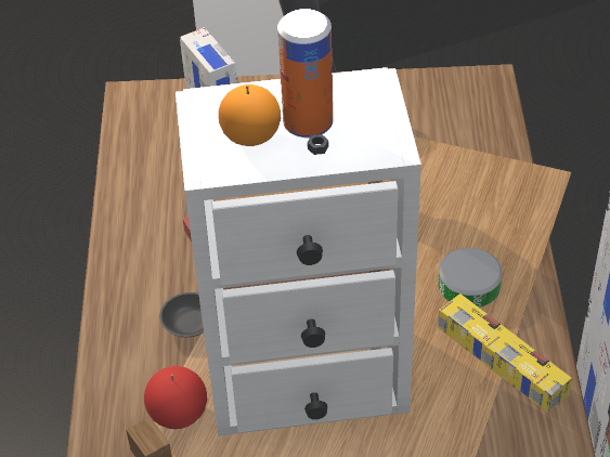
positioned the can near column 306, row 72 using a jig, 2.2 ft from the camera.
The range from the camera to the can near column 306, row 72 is 2.2 ft.
